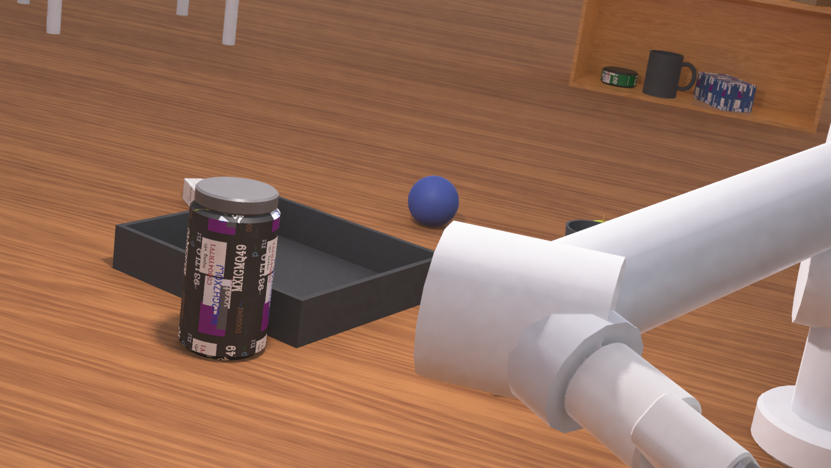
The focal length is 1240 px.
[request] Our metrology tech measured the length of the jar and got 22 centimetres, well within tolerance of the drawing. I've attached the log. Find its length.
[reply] 22 centimetres
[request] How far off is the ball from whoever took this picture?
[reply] approx. 211.7 centimetres
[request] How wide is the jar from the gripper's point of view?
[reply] approx. 10.5 centimetres
